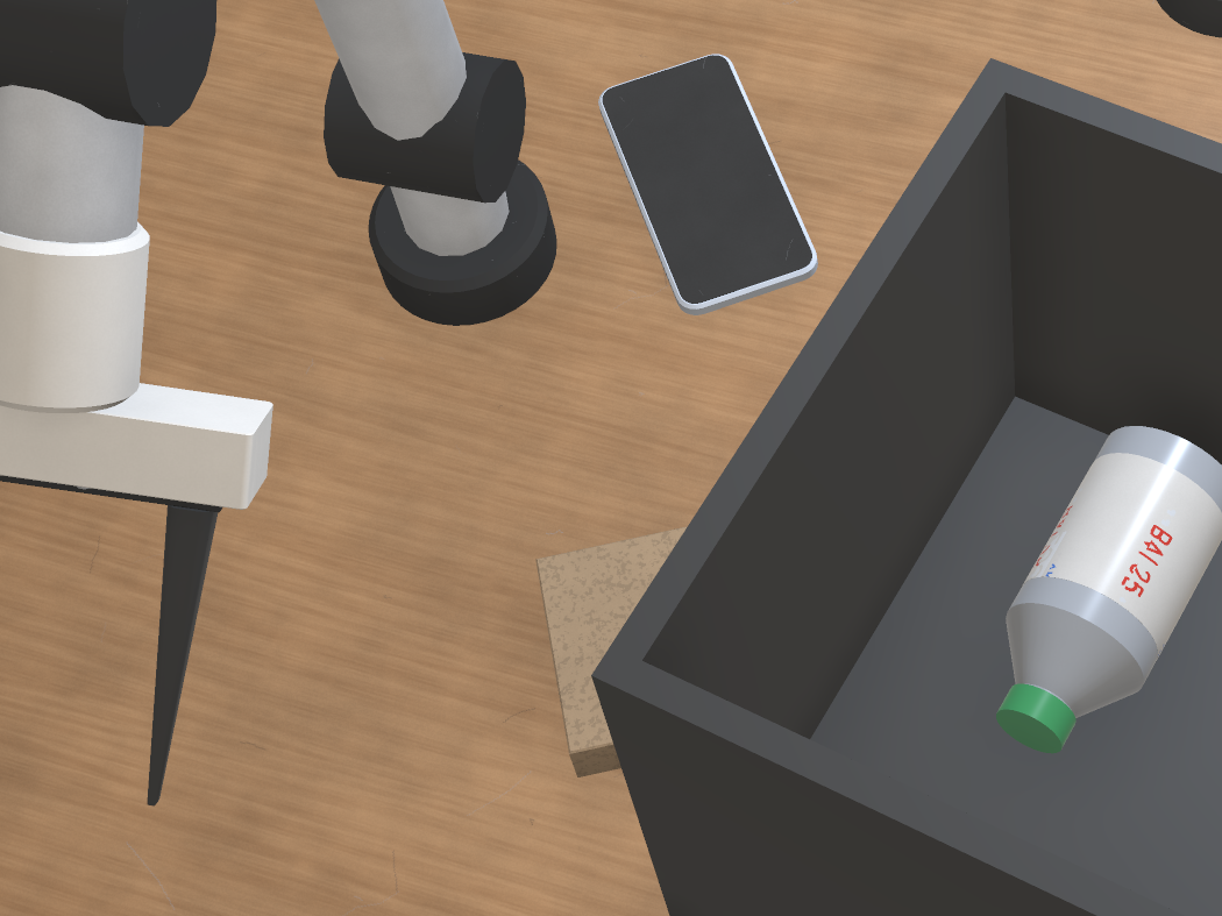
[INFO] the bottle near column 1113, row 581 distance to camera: 112.2 cm.
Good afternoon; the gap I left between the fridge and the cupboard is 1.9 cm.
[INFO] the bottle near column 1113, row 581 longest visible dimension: 14.4 cm.
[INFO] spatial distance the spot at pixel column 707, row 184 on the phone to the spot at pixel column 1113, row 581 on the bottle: 31.7 cm.
